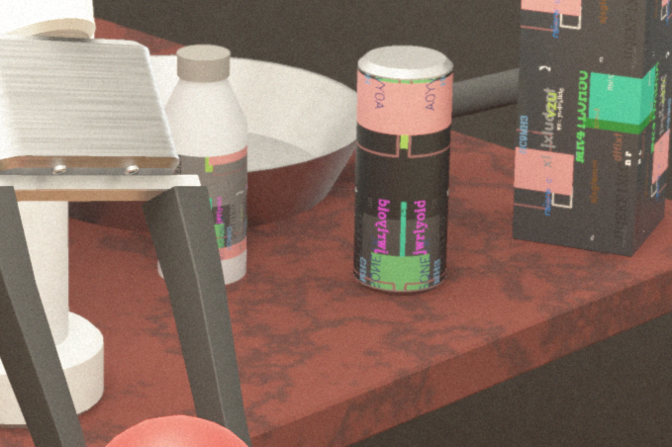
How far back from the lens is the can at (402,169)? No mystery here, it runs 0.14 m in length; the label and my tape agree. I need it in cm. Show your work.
True size ≈ 14.0 cm (as stated)
Opposite edges: (400, 295), (405, 46)
Apparent size = √((405 − 400)² + (295 − 46)²) = 249 px
Focal length ≈ 2840 px
Distance = focal length × true size / apparent size = 2840 × 14.0 / 249 = 159.7 cm
